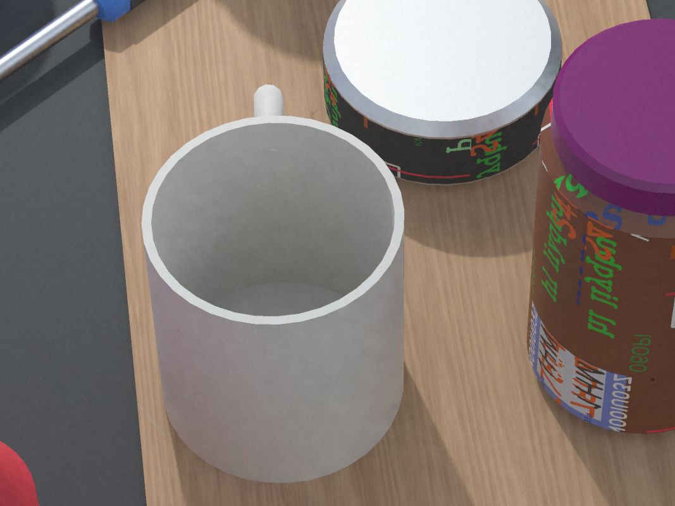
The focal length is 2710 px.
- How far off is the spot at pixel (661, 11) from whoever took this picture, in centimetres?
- 101.7 cm.
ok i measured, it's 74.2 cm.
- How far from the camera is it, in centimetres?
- 74.2 cm.
